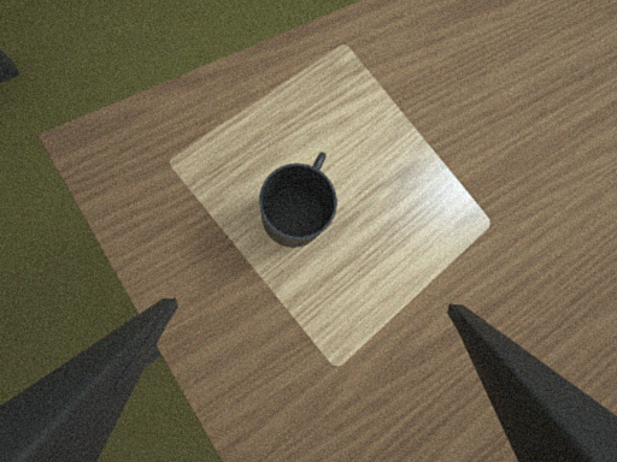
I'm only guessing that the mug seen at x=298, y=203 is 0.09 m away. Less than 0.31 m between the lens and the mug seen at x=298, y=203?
nope
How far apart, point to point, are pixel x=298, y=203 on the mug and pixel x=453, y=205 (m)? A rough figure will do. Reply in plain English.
0.24 m
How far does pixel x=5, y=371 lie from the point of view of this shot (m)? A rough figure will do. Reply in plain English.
Close to 1.1 m.
